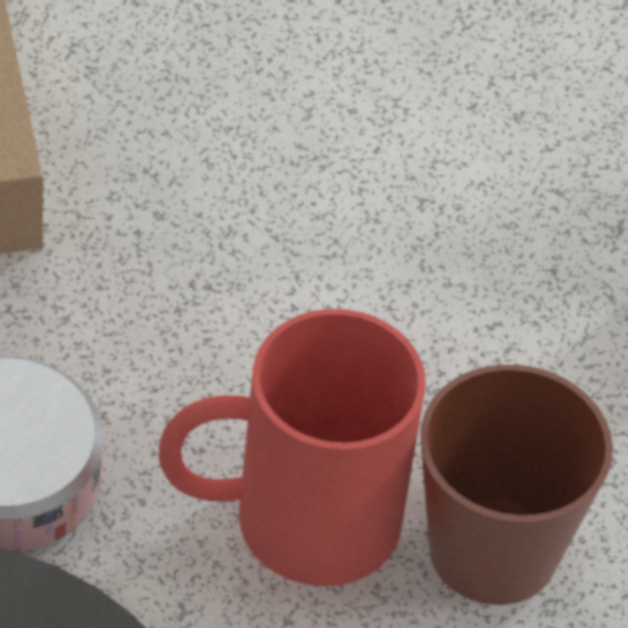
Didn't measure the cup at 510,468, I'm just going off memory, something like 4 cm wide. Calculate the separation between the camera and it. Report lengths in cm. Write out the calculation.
Actual size ≈ 7.4 cm
Opposite edges: (420, 436), (579, 523)
Size in the image = sqrt((579 - 420)^2 + (523 - 436)^2) = 181 px
Focal length ≈ 3420 px
Distance = focal length * actual size / size in the image = 3420 * 7.4 / 181 = 139.8 cm
